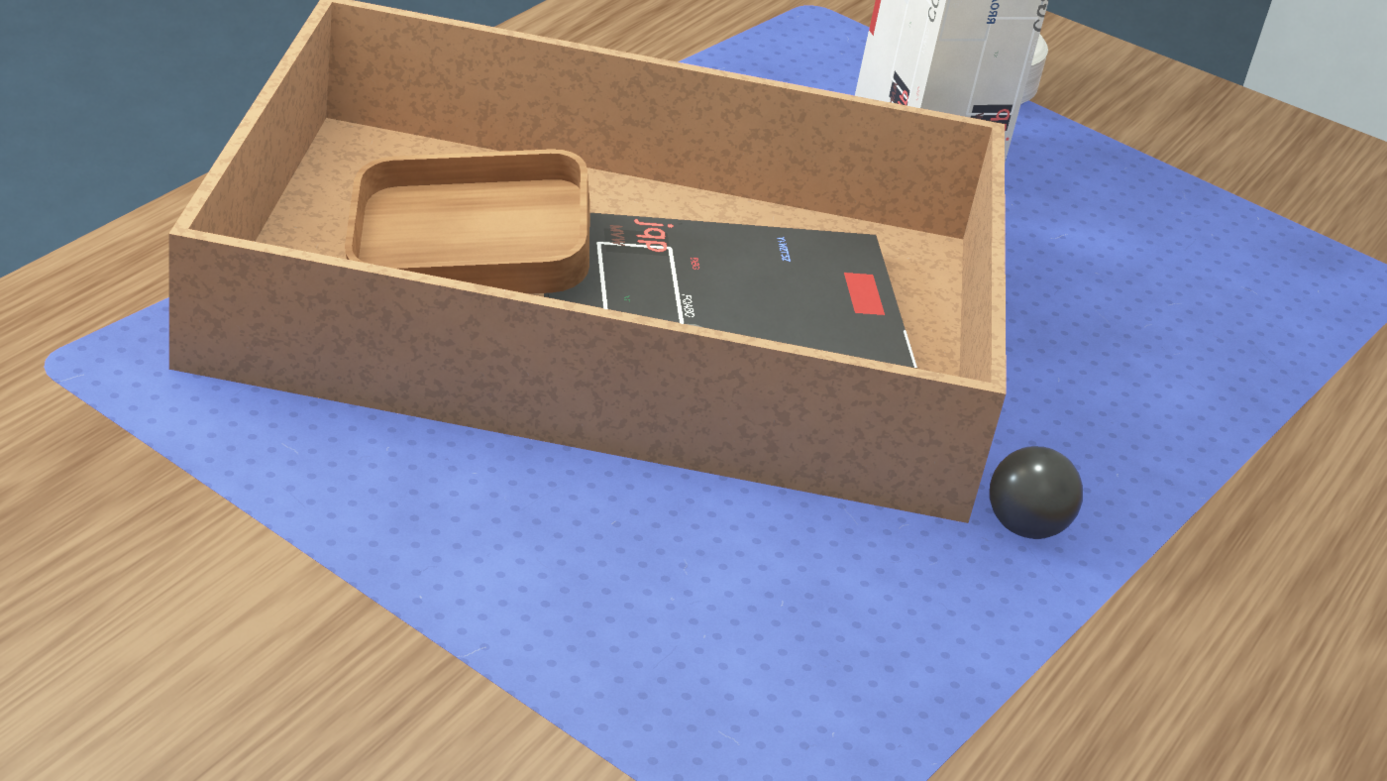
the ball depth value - 0.933 metres
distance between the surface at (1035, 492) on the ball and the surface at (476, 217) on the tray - 0.33 metres
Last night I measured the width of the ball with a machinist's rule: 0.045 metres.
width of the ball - 0.045 metres
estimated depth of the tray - 1.168 metres
